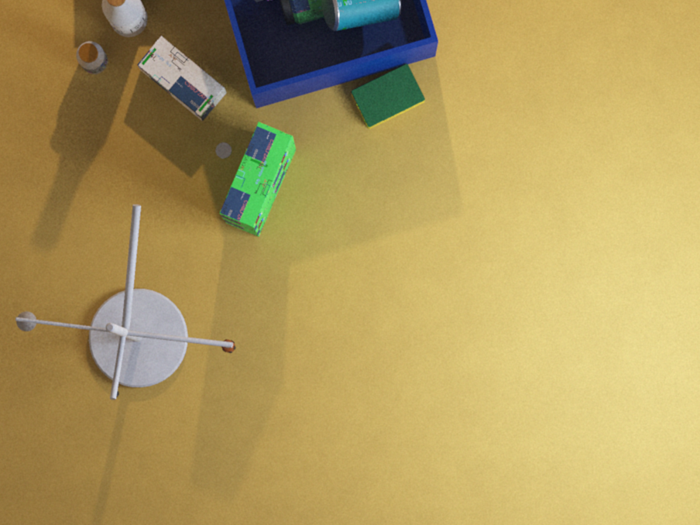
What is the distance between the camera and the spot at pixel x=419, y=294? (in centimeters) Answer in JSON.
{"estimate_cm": 419}

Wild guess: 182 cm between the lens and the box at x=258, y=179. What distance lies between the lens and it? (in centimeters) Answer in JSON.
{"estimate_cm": 400}

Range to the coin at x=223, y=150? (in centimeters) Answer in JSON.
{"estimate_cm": 421}

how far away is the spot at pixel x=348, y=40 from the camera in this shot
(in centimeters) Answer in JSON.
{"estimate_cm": 422}

